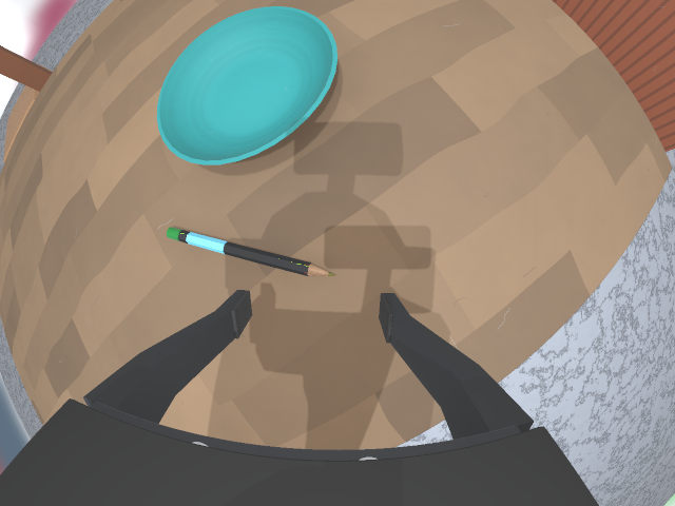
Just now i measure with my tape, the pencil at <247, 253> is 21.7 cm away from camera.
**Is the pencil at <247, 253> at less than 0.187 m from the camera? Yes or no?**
no

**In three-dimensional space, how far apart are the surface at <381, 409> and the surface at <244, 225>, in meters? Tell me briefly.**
I get 0.2 m.

